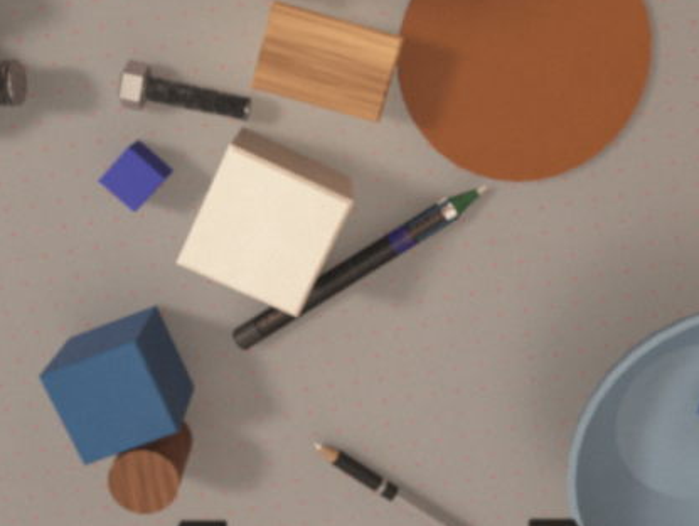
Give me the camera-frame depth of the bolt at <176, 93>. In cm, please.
30.4 cm
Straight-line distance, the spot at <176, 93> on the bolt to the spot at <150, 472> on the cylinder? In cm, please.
14.4 cm
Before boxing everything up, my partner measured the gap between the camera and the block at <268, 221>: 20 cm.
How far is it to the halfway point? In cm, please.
10 cm
